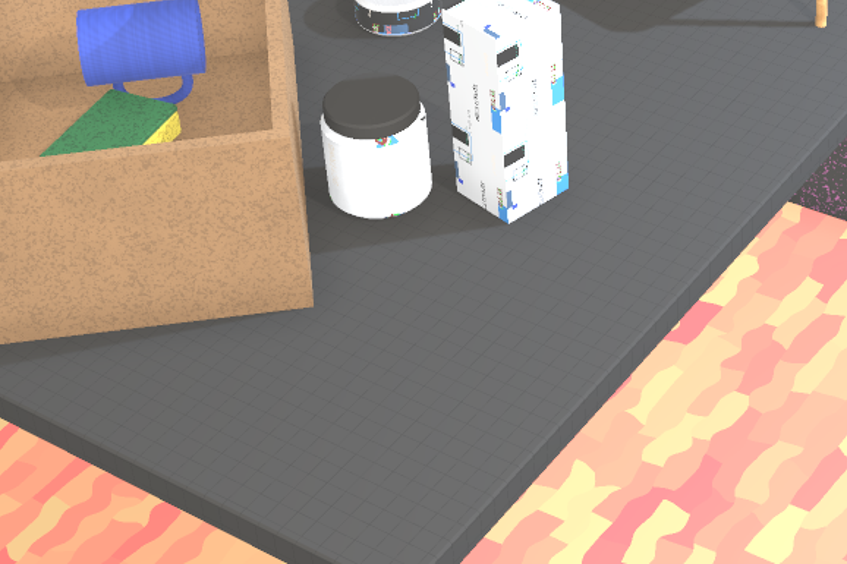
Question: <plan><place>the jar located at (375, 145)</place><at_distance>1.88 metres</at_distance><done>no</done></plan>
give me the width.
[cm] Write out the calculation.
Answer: Depth ≈ 179.4 cm
Edges: (324, 150), (427, 140)
Size in pixels = sqrt((427 - 324)^2 + (150 - 140)^2) = 103 px
Focal length ≈ 2130 px
Real size = depth * size in pixels / focal length = 179.4 * 103 / 2130 = 8.7 cm
